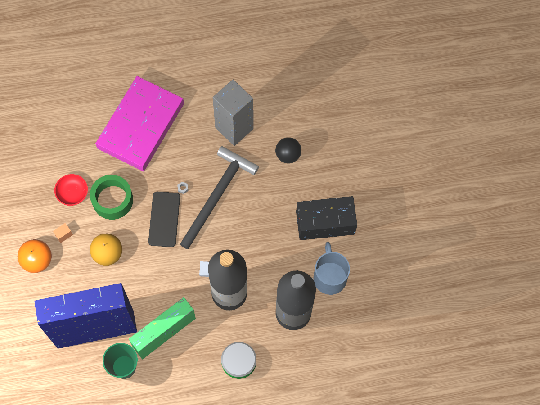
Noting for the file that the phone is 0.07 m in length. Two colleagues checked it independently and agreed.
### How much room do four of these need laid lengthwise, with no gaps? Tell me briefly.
Going by the figure you gave, it's 0.28 m.

